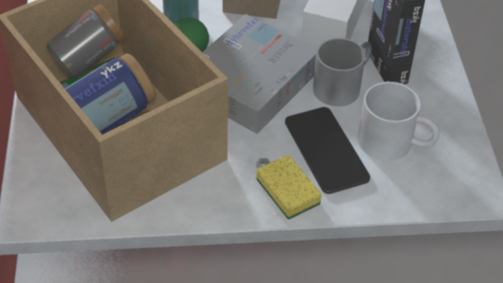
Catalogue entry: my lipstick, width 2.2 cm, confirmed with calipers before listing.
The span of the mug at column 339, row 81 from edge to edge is 7 cm.
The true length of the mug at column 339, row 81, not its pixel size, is 11 cm.
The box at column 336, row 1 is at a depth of 149 cm.
